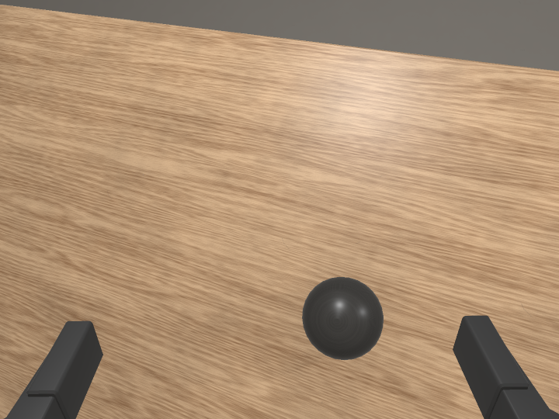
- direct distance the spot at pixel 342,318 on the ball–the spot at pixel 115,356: 21.9 cm
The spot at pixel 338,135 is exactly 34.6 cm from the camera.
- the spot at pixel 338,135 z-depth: 34.6 cm
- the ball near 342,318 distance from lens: 26.6 cm
